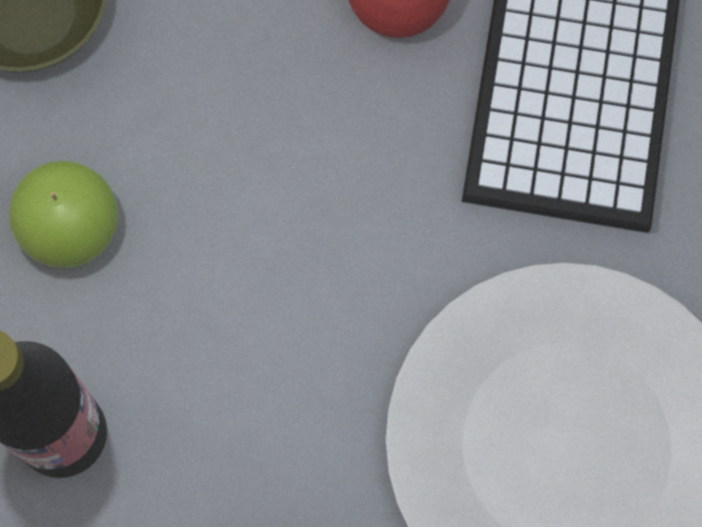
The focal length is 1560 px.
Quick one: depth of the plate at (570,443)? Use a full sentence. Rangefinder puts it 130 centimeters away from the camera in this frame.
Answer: The depth of the plate at (570,443) is 130 centimeters.
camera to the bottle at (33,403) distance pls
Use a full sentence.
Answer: Seen from the camera, the bottle at (33,403) lies at a depth of 109 centimeters.
